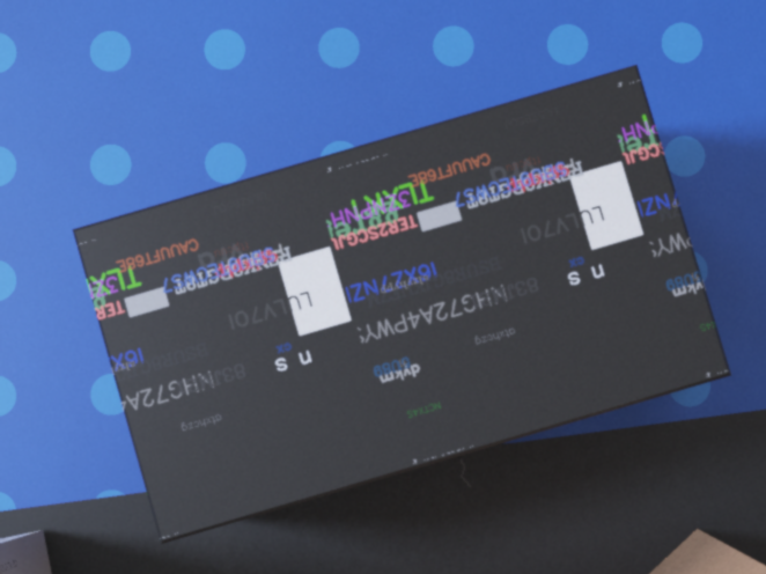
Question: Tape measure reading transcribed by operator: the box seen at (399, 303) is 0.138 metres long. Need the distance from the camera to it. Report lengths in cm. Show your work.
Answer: Actual size = 13.8 cm (your figure)
Edges: (117, 386), (683, 220)
Size in pixels = √((683 − 117)² + (386 − 220)²) = 590 px
Focal length ≈ 1260 px
Depth = focal length × actual size ÷ size in pixels = 1260 × 13.8 ÷ 590 = 29.5 cm
